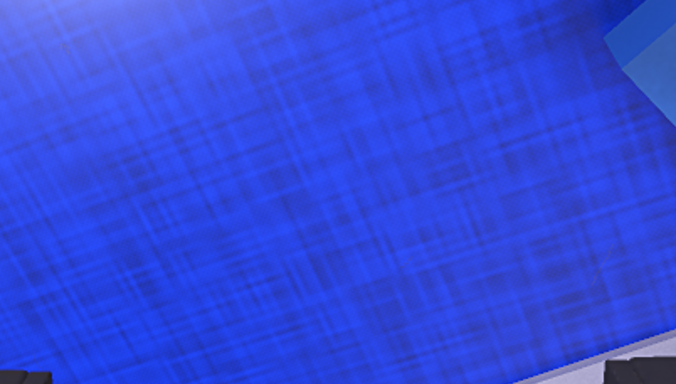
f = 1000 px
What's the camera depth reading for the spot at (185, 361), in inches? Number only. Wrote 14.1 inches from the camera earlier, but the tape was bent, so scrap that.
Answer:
11.6
